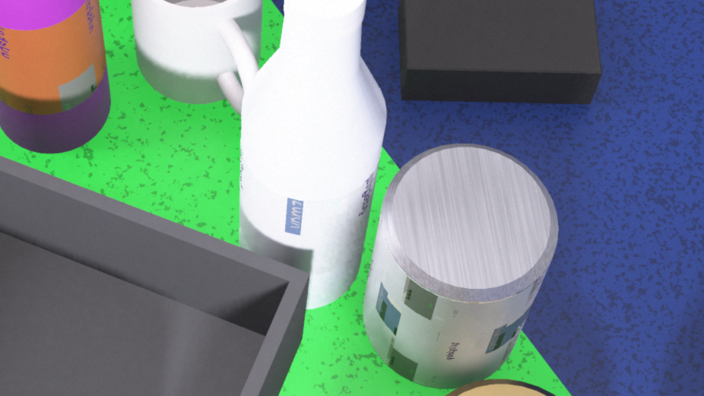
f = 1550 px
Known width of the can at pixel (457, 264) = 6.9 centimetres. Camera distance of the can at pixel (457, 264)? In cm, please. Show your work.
Actual size = 6.9 cm (given)
Endpoints: (375, 239), (536, 293)
Size in the image = √((536 - 375)² + (293 - 239)²) = 170 px
Distance from the camera = focal length × actual size / size in the image = 1550 × 6.9 / 170 = 62.9 cm
